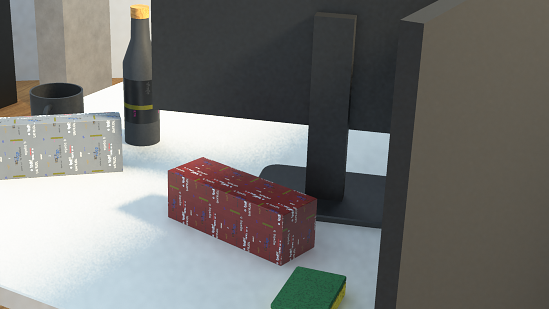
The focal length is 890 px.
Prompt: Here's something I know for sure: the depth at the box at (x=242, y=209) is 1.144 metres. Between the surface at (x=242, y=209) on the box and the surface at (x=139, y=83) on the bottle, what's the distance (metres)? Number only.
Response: 0.398

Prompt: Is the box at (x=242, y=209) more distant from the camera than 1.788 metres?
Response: Nope.

